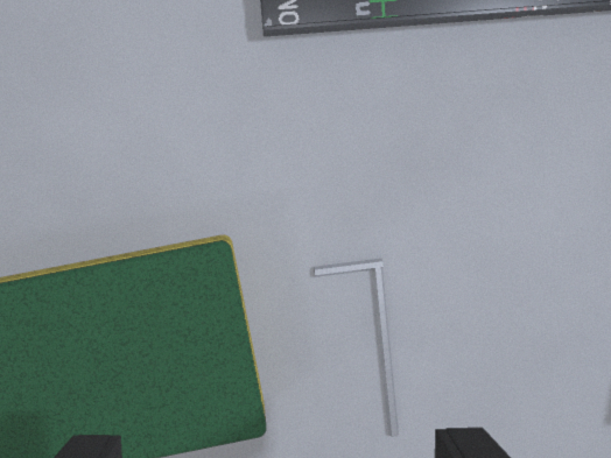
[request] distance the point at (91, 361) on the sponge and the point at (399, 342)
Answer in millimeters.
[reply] about 108 mm
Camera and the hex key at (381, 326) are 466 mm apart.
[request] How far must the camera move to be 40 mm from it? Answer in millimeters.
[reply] 426 mm
